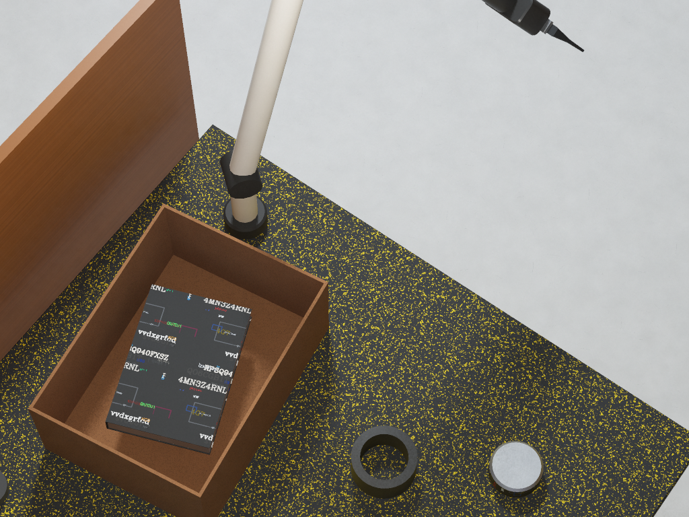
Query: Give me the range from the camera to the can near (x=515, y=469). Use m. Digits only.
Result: 2.68
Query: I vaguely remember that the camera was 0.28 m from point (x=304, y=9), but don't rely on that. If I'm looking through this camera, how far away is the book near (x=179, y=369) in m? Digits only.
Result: 2.68
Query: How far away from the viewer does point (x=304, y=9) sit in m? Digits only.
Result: 3.9
